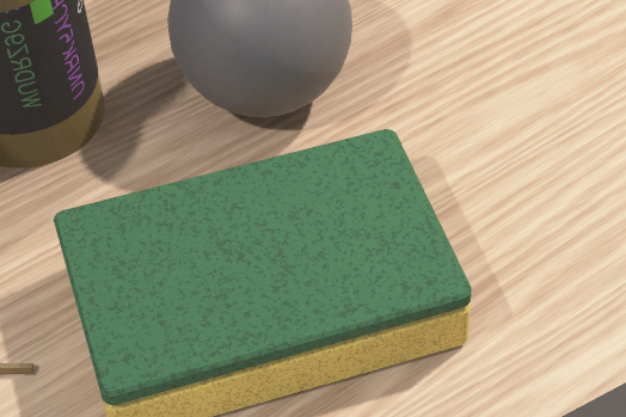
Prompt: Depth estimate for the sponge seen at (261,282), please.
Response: approximately 39 cm

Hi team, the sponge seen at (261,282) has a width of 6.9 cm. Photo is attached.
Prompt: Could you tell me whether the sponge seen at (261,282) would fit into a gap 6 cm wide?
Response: no

